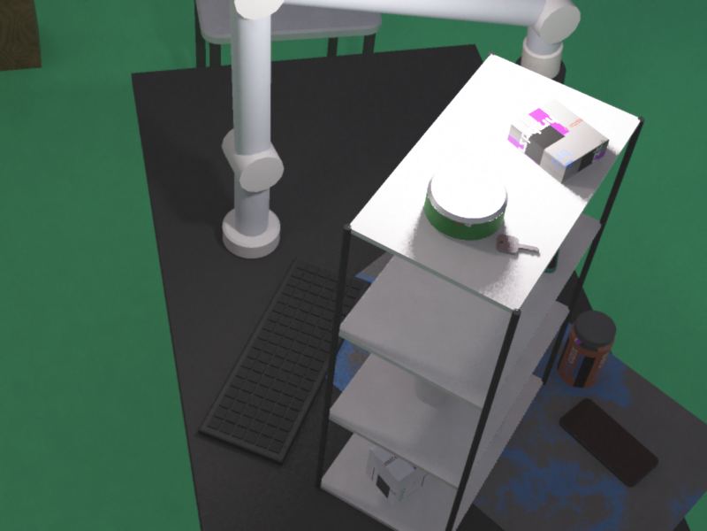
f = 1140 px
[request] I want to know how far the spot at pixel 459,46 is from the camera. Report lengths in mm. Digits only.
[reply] 2245
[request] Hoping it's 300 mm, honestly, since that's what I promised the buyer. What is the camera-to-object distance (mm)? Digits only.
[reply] 2245
